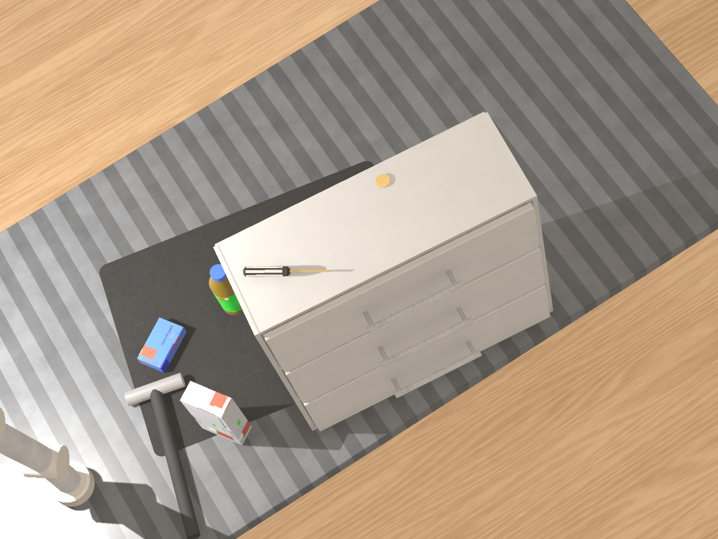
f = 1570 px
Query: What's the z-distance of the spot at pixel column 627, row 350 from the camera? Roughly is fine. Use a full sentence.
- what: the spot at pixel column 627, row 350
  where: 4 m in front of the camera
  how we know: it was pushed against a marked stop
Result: The z-distance from the camera to the spot at pixel column 627, row 350 is 4 m.
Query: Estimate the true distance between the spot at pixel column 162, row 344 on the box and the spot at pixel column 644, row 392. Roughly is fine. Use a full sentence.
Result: A straight line from the spot at pixel column 162, row 344 on the box to the spot at pixel column 644, row 392 would be 1.3 m long.
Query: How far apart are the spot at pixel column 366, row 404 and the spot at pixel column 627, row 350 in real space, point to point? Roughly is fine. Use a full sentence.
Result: The segment joining the spot at pixel column 366, row 404 and the spot at pixel column 627, row 350 has a length of 1.1 m.
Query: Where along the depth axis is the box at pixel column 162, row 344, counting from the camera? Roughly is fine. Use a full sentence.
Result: The range from the camera to the box at pixel column 162, row 344 is 3.3 m.
